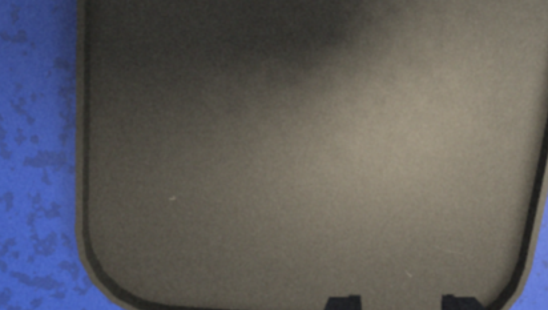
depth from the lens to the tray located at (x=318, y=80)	22.1 cm
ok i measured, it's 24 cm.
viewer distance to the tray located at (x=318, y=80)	24 cm
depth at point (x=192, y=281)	26.4 cm
